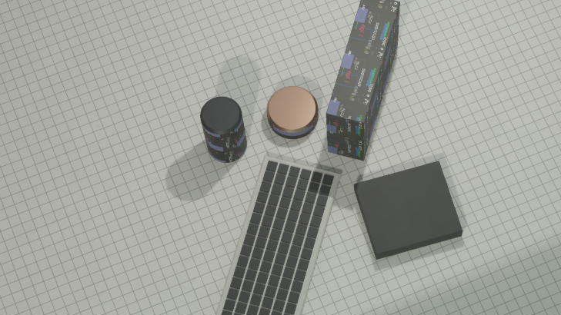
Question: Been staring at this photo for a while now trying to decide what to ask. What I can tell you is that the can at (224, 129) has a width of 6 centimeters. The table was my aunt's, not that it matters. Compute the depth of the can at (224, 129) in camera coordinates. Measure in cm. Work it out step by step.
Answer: Actual size = 6.0 cm (given)
Edges: (204, 134), (243, 124)
Size in pixels = √((243 − 204)² + (134 − 124)²) = 40 px
Focal length ≈ 1460 px
Distance from the camera = focal length × actual size ÷ size in pixels = 1460 × 6.0 ÷ 40 = 219.0 cm
